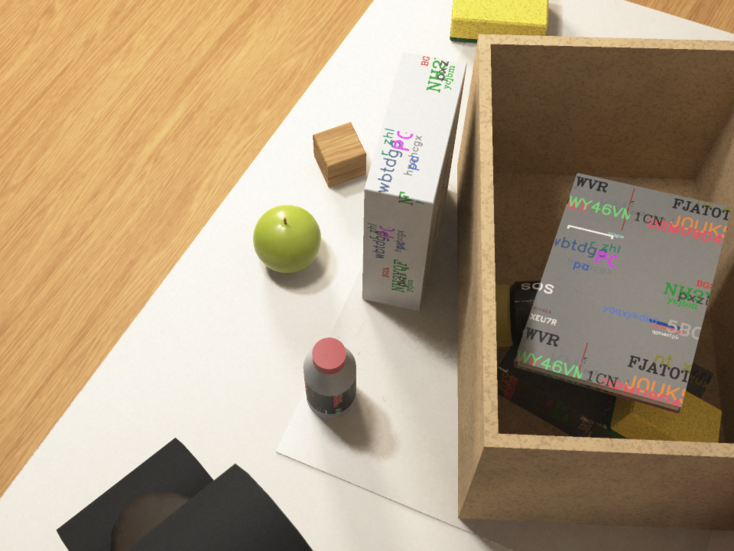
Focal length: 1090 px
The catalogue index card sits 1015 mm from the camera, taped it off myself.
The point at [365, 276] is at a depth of 1056 mm.
